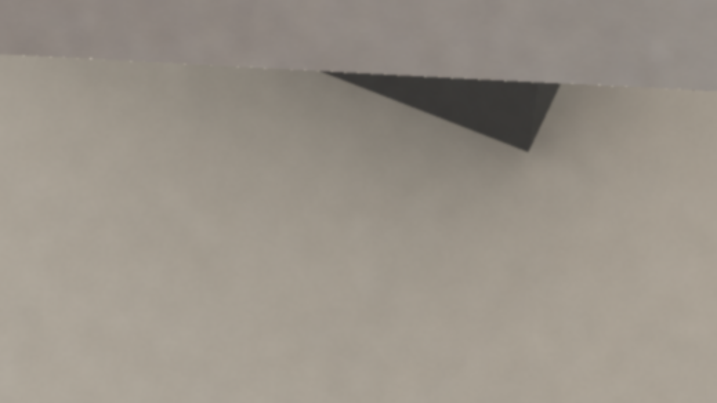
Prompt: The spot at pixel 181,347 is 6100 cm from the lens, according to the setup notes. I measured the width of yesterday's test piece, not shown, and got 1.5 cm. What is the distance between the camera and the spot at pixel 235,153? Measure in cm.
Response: 54.2 cm

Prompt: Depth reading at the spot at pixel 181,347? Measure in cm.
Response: Roughly 52.9 cm. The 6100 cm figure must have the wrong number or unit.

